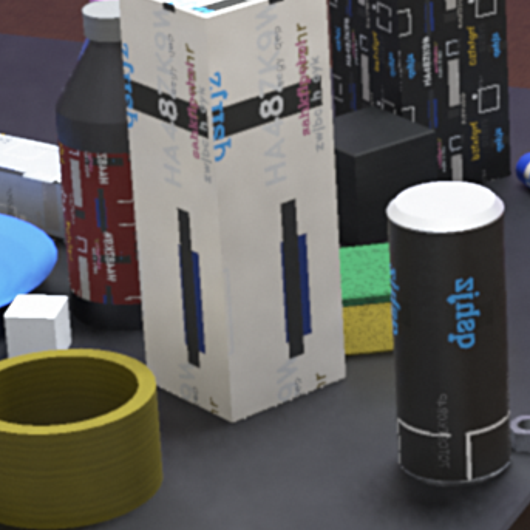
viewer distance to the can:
1.43 m.
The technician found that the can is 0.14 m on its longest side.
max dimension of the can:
0.14 m.
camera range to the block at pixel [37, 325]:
1.6 m.
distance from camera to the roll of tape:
1.43 m.
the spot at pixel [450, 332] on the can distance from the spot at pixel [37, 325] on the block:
0.27 m.
